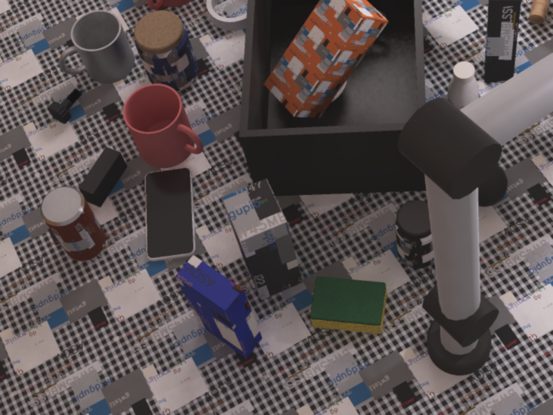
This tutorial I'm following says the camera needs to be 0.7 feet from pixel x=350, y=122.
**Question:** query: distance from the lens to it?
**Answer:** 5.5 feet

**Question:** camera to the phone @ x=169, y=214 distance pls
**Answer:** 5.3 feet

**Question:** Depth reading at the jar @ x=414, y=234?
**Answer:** 4.7 feet

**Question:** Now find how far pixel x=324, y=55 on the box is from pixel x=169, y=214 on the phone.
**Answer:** 1.1 feet

